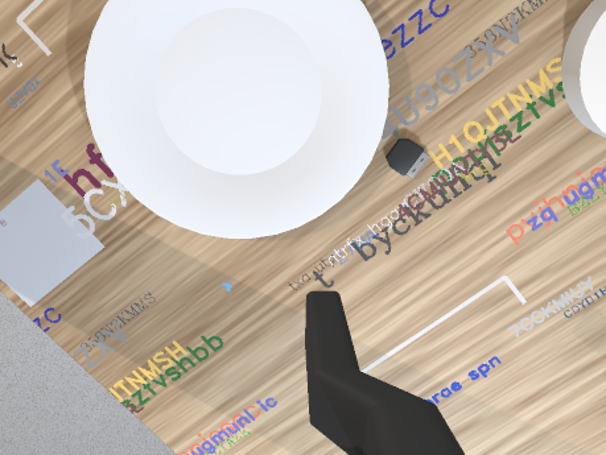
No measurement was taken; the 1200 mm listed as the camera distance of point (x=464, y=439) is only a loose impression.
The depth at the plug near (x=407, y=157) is 384 mm.
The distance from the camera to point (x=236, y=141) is 378 mm.
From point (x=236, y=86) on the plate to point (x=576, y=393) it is 370 mm.
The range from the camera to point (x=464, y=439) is 488 mm.
